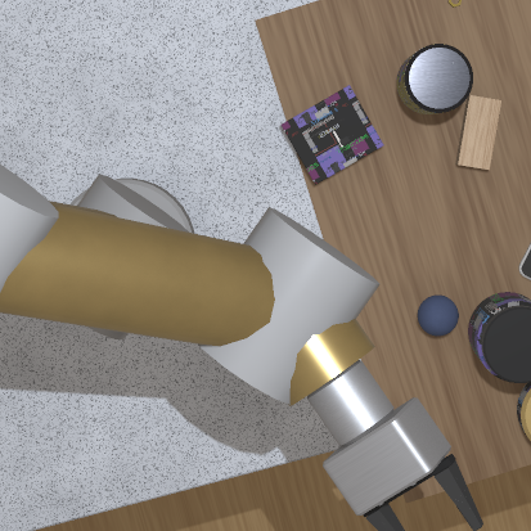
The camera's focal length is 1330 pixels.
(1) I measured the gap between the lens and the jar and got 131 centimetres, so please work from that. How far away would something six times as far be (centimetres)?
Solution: 786 centimetres
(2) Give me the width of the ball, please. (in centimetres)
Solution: 4 centimetres
